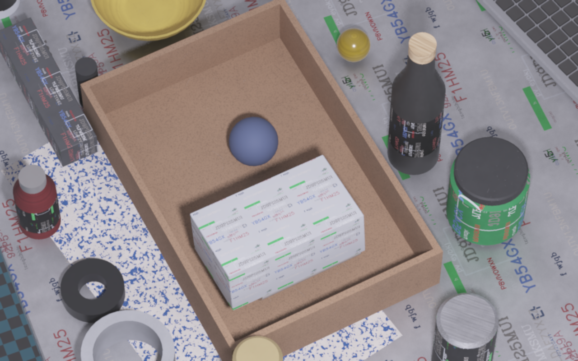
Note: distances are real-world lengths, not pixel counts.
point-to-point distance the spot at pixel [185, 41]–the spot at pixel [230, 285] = 0.34 m
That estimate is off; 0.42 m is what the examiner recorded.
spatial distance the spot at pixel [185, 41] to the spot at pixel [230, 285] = 0.42 m
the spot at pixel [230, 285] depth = 3.3 m
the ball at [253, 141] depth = 3.49 m
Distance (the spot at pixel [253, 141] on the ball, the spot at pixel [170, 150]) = 0.14 m
